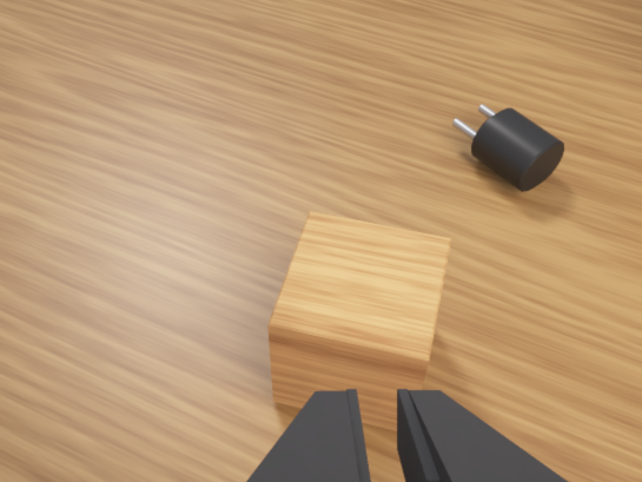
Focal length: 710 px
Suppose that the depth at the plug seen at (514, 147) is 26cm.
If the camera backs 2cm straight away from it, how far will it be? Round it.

28cm

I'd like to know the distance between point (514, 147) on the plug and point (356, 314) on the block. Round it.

11cm

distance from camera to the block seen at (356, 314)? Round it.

18cm

